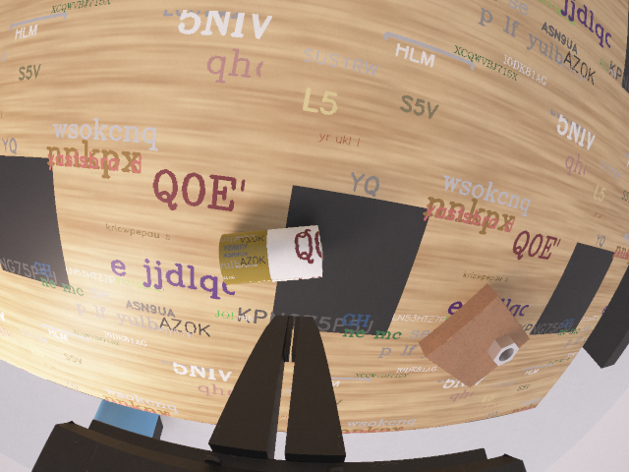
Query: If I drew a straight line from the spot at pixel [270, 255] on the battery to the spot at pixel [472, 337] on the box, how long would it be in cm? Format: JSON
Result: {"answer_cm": 19.1}
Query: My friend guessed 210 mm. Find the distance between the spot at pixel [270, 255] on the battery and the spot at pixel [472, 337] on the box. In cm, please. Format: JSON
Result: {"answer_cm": 19.1}
